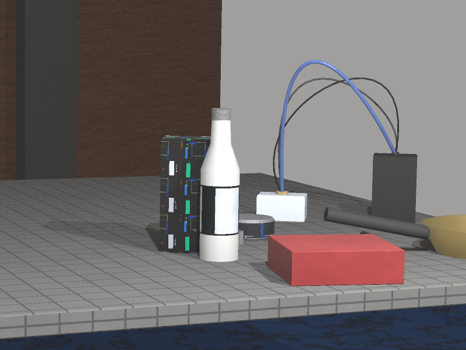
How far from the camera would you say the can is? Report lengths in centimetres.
230 cm
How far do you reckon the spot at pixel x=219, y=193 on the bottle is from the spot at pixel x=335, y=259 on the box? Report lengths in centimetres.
25 cm
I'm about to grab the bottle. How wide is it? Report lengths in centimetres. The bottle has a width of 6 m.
It looks closer to 6 cm, so I'd double-check that 6 m.
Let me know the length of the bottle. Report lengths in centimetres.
23 cm
